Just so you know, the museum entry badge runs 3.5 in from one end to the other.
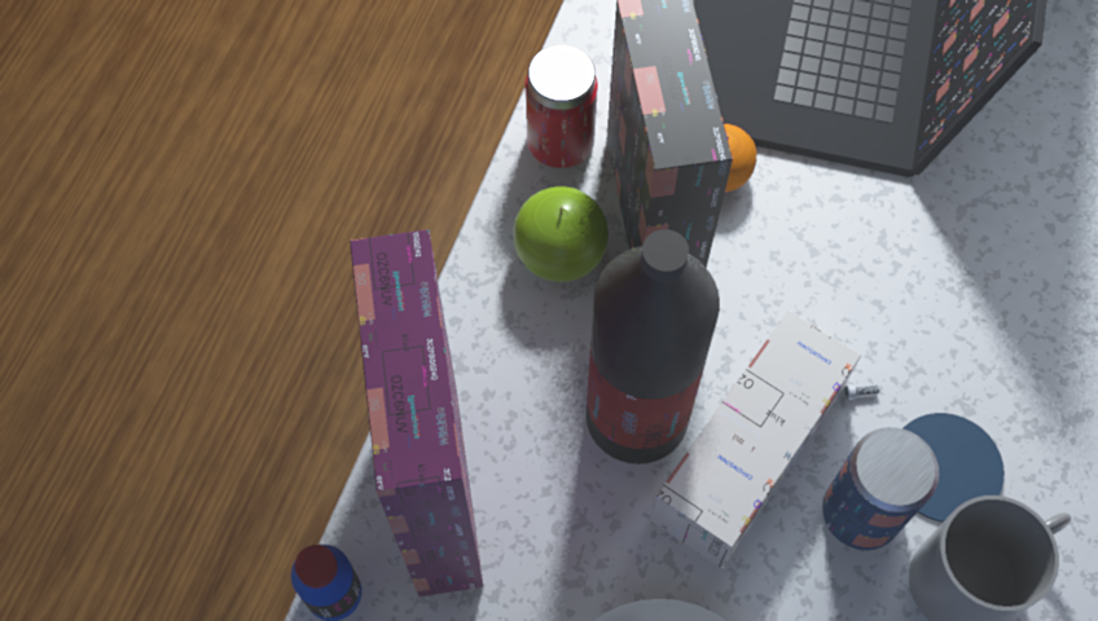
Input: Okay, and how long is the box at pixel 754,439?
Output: 8.1 in
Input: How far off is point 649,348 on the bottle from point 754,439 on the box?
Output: 7.7 in
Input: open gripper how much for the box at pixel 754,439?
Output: 2.8 in
